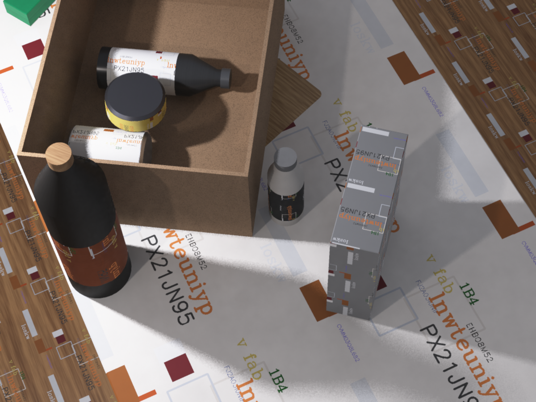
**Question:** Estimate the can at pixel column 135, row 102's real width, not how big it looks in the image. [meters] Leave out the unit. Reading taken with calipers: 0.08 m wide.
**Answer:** 0.08

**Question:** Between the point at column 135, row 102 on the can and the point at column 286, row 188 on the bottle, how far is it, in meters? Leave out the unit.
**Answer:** 0.24

